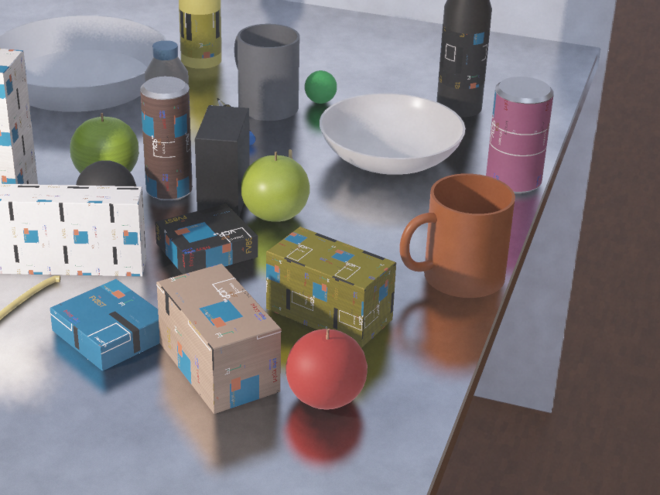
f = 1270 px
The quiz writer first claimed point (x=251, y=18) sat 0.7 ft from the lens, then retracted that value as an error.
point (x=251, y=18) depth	6.3 ft.
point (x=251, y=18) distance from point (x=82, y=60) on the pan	0.9 ft.
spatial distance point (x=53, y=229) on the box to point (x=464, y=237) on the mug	1.4 ft.
